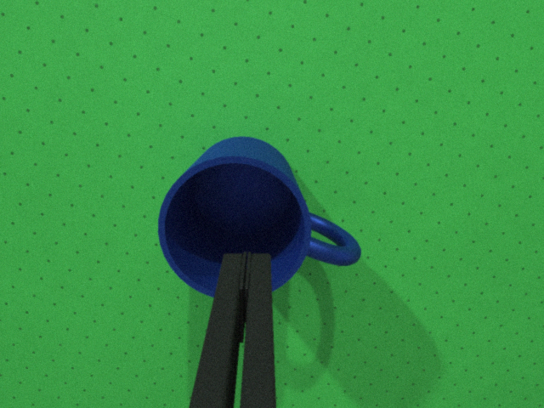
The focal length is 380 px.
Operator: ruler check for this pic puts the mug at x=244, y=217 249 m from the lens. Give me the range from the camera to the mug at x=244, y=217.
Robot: That 249 m doesn't fit this picture. I'd estimate 249 mm.
